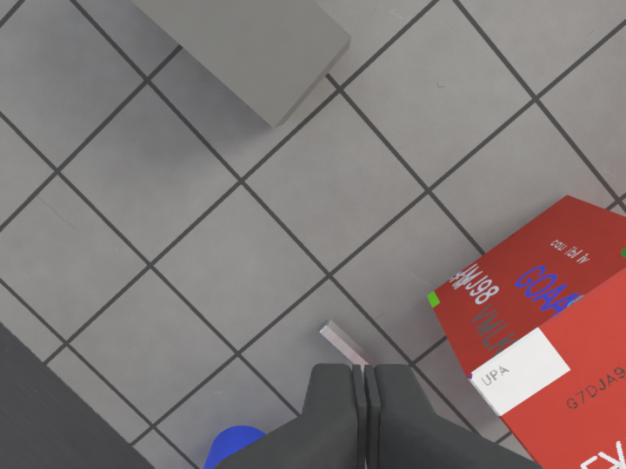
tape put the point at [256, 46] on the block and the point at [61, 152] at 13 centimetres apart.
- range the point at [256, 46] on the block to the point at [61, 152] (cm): 13
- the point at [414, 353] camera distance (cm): 32
